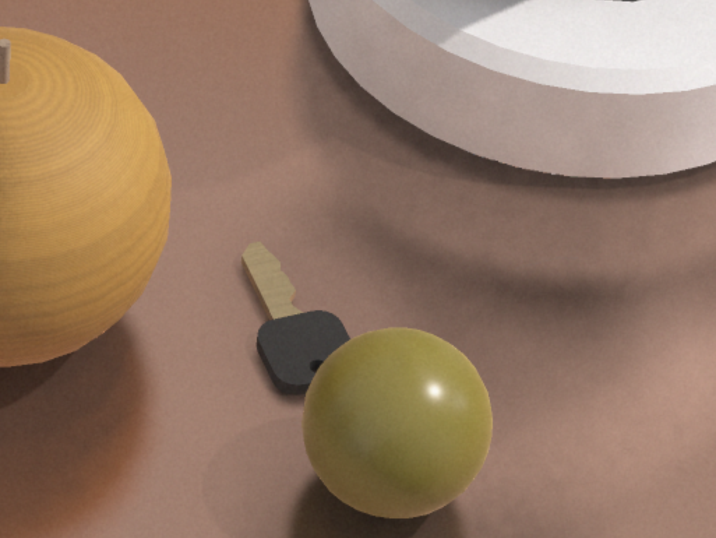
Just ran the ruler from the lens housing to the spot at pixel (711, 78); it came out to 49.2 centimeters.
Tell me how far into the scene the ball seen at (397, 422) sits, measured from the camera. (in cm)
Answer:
42.7
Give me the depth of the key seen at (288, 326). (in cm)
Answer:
47
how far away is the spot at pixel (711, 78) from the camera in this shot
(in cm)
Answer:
49.2
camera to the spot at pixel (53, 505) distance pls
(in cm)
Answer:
44.2
